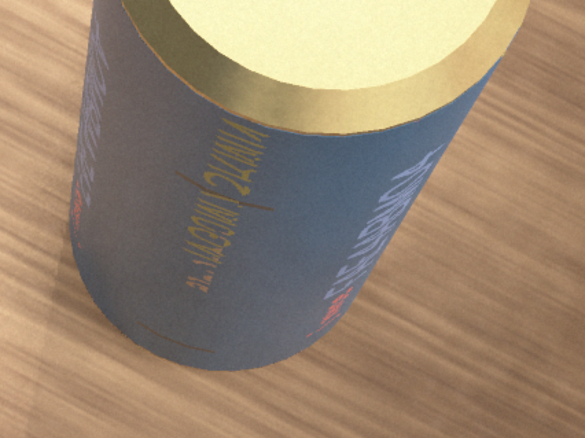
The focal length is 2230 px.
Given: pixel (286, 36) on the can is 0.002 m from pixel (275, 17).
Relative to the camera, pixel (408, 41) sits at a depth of 0.195 m.
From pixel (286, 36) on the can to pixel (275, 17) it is 0.002 m.
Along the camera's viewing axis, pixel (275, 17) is 0.194 m out.
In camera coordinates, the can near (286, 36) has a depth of 0.193 m.
